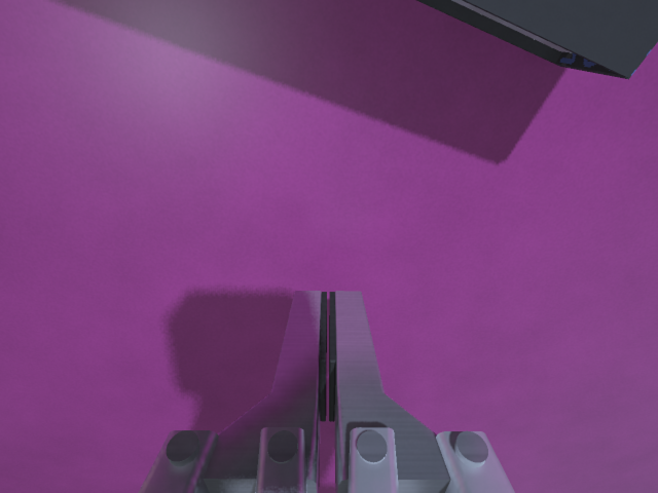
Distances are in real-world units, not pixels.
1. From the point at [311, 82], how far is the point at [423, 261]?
around 5.6 cm
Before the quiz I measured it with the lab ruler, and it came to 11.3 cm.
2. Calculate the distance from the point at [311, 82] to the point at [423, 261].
11.3 cm
